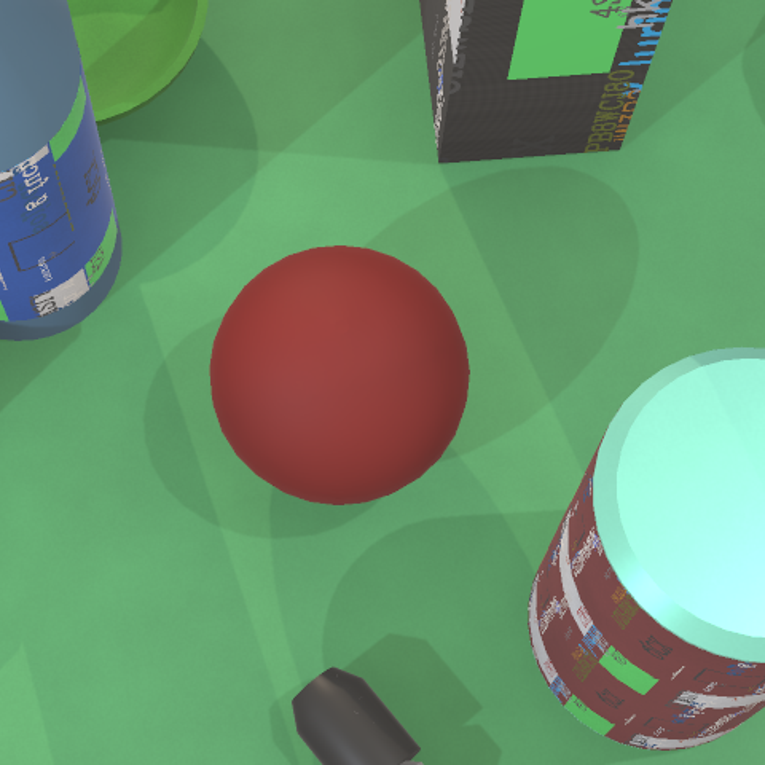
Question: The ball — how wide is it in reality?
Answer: 0.06 meters

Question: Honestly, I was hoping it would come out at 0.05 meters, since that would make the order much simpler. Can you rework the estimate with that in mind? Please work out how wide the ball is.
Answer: 0.06 meters

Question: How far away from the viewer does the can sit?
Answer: 0.35 meters

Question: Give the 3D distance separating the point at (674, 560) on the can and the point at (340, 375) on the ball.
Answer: 0.11 meters

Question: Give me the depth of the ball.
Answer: 0.43 meters

